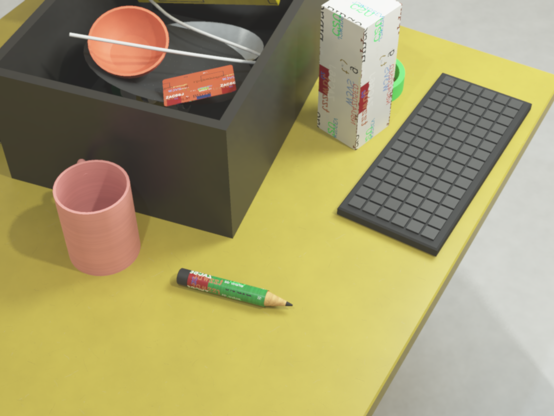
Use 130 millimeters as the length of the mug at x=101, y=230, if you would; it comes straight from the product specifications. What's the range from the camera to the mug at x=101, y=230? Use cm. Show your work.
True span ≈ 13.0 cm (from the question)
Edges: (86, 161), (106, 275)
Span in the image = √((106 − 86)² + (275 − 161)²) = 116 px
Focal length ≈ 920 px
Distance from the camera = focal length × true span ÷ span in the image = 920 × 13.0 ÷ 116 = 103.1 cm
